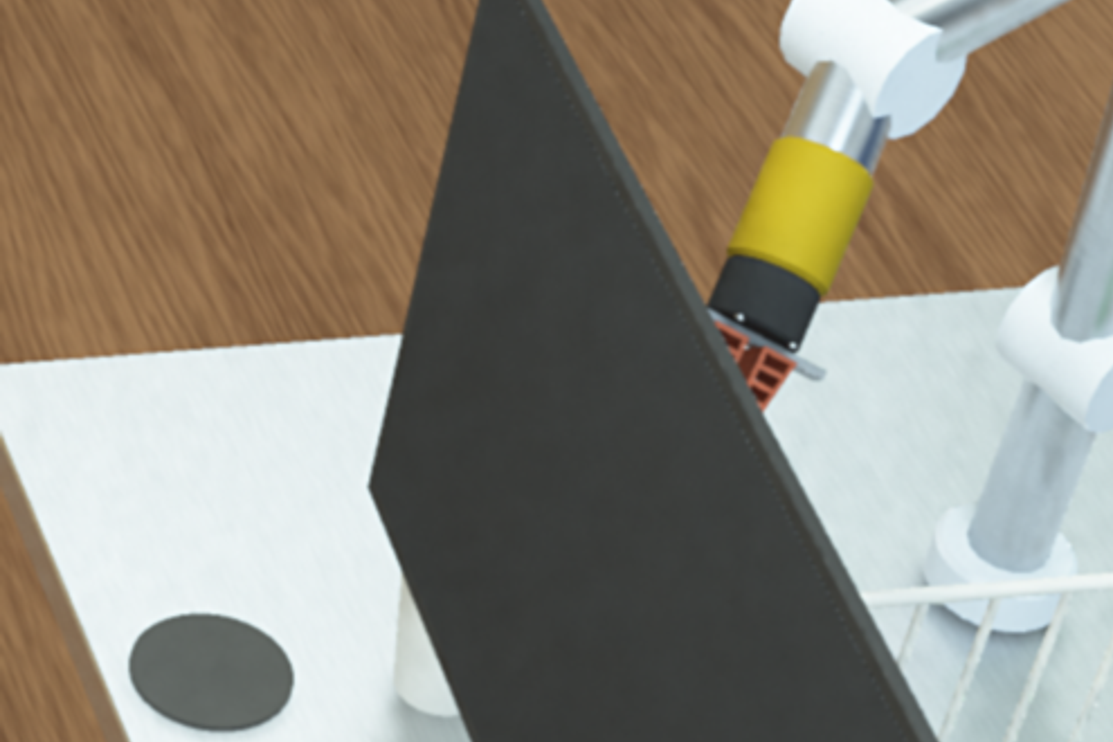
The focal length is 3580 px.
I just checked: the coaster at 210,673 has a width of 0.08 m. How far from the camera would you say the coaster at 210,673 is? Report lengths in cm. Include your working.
Actual span ≈ 8.0 cm, as given
Edges: (129, 673), (293, 673)
Span in pixels = 293 − 129 = 164 px
Depth = focal length × actual span / span in pixels = 3580 × 8.0 / 164 = 174.6 cm
